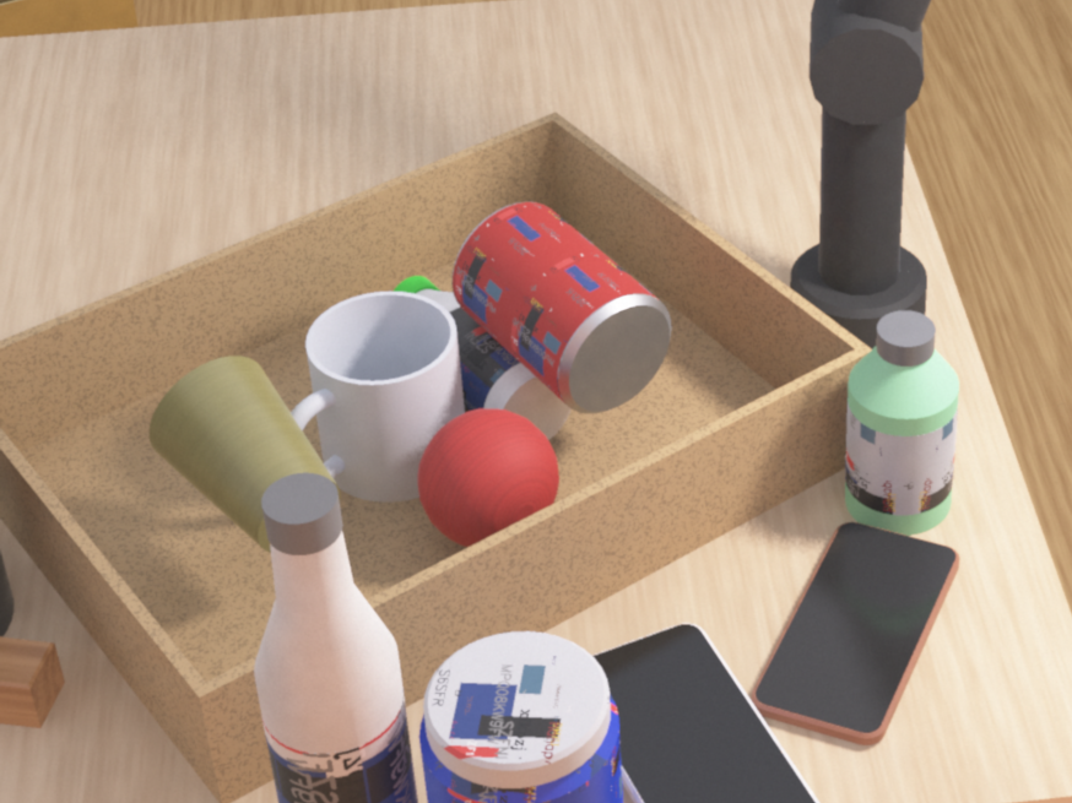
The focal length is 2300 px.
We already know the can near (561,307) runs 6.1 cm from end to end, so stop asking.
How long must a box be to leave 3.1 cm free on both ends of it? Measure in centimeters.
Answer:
12.3
